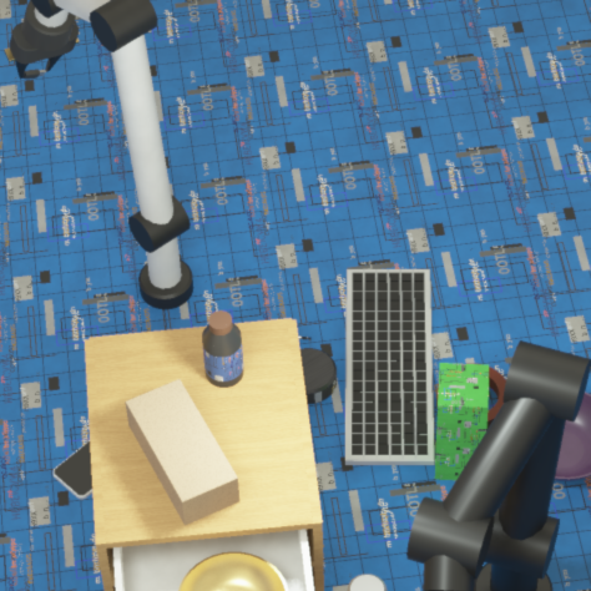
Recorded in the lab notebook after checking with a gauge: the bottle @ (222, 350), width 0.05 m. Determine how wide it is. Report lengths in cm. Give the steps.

True span = 5.0 cm, as given
Answer: 5.0 cm
